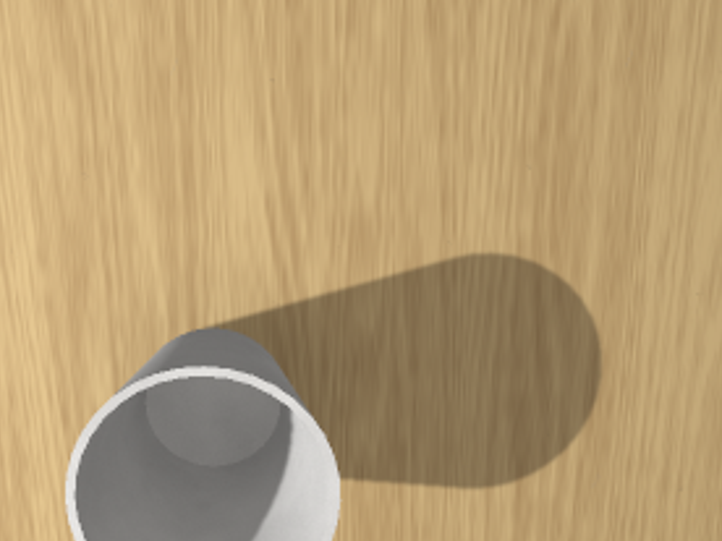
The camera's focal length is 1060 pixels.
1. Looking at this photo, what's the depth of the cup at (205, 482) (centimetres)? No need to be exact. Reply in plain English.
Seen from the camera, the cup at (205, 482) lies at a depth of 41 cm.
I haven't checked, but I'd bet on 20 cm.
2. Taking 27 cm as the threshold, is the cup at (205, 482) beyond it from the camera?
Yes
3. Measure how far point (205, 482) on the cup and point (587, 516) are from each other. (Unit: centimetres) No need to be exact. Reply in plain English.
Point (205, 482) on the cup and point (587, 516) are 17 cm apart.
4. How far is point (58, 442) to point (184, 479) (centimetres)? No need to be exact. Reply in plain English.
The straight-line distance between point (58, 442) and point (184, 479) is 6 cm.
